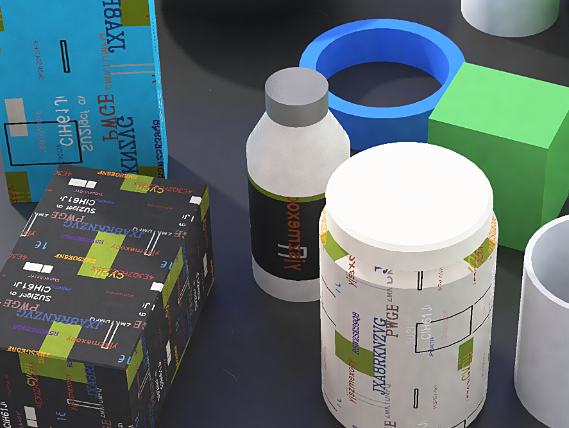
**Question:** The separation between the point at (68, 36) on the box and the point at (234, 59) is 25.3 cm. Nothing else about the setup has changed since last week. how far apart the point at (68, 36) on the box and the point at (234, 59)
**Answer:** 25.3 cm.

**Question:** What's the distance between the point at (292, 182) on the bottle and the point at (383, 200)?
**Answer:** 12.6 cm.

